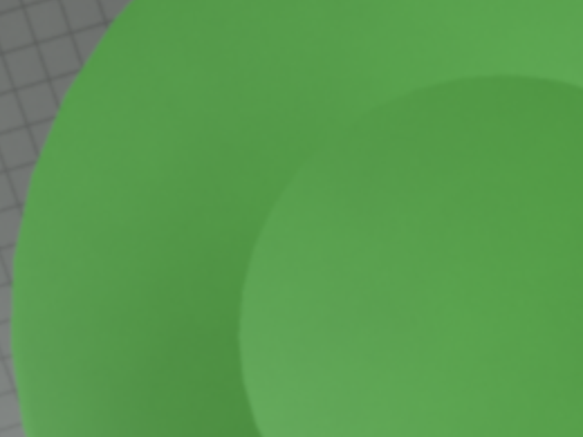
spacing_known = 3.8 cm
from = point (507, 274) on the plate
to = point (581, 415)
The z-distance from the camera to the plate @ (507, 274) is 18.1 cm.
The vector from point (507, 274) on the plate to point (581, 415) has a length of 3.8 cm.
